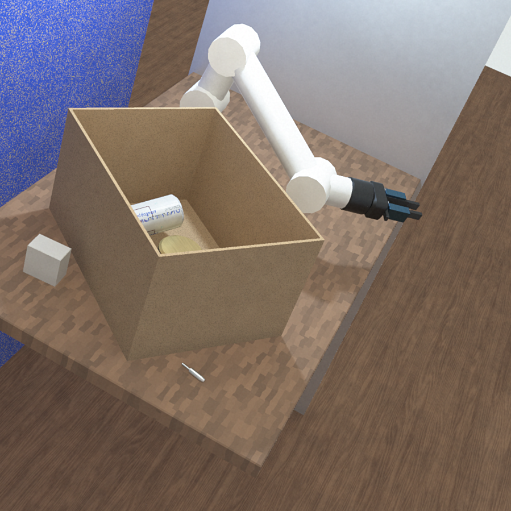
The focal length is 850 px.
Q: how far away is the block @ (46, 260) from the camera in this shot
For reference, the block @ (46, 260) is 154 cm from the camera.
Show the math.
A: Depth ≈ 154.0 cm (given)
There's nothing to calculate: the depth is 154.0 cm.
